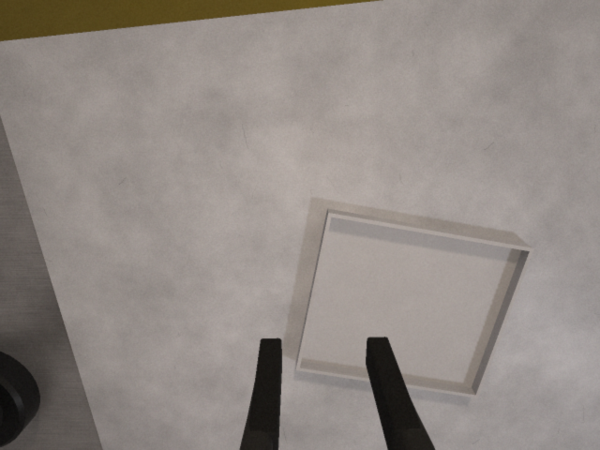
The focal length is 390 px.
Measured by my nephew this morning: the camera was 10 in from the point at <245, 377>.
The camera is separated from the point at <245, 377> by 10 in.
